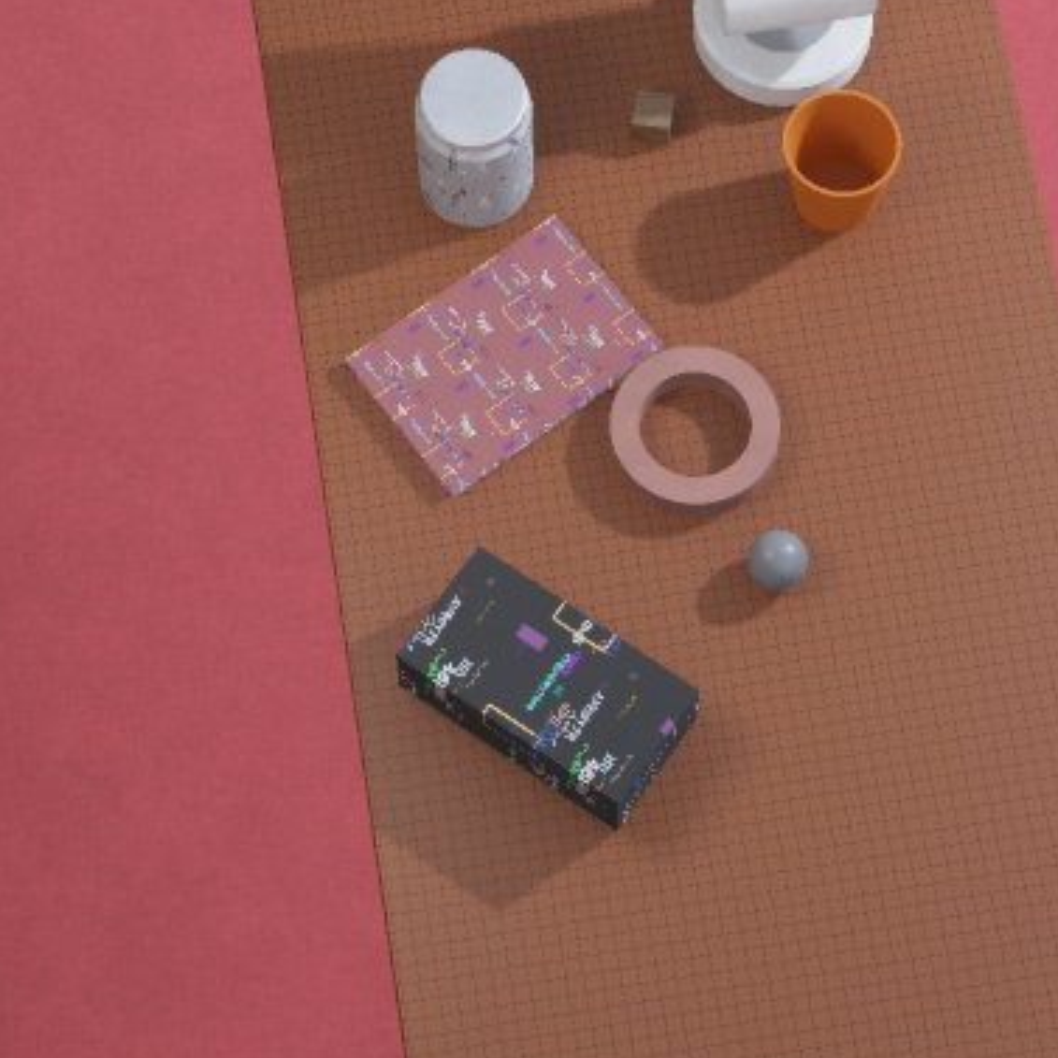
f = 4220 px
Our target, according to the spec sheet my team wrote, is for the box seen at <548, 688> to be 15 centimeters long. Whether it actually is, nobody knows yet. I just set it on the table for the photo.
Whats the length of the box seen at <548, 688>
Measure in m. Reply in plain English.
Roughly 0.18 metres.
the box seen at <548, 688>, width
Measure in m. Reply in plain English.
Roughly 0.1 metres.
